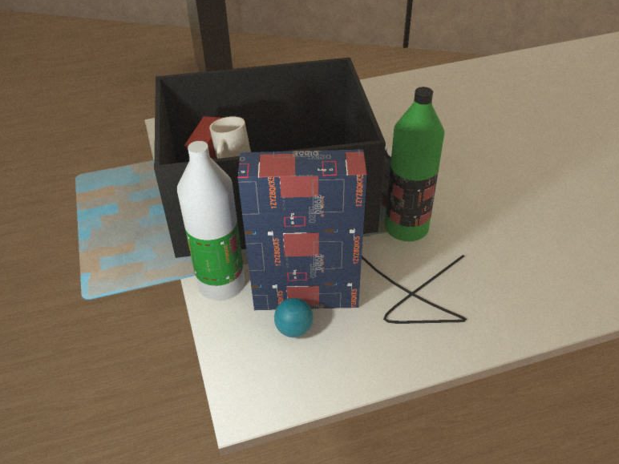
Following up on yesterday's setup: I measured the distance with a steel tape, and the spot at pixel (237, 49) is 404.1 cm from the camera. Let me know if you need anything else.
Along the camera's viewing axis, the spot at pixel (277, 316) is 123.4 cm out.
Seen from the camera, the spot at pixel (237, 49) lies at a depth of 404.1 cm.
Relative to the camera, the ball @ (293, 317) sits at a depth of 121.8 cm.
